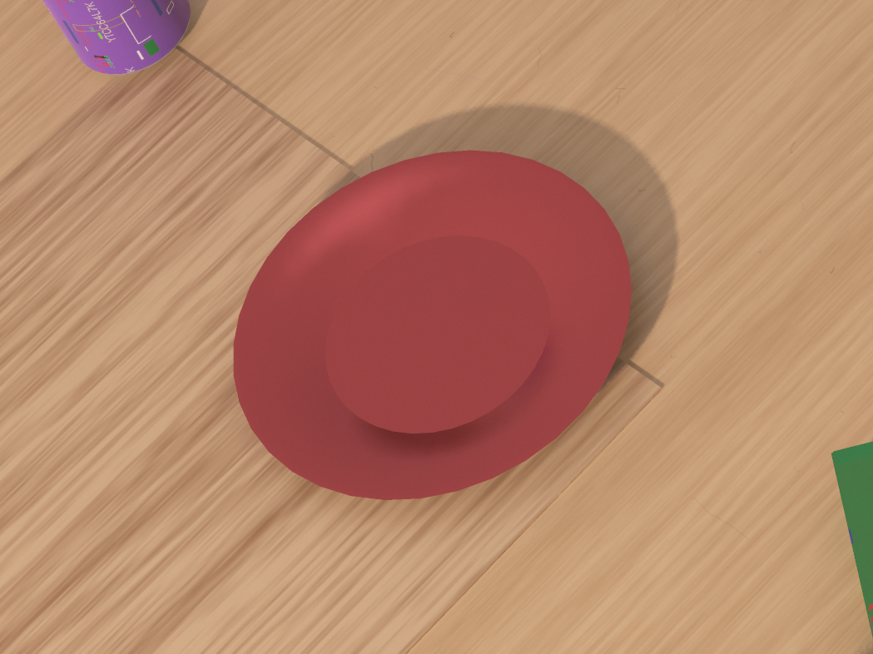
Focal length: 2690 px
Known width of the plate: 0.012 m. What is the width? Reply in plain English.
About 0.19 m, going by the photo. Is 0.012 m a typo?
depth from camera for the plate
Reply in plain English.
That's 1.28 m.
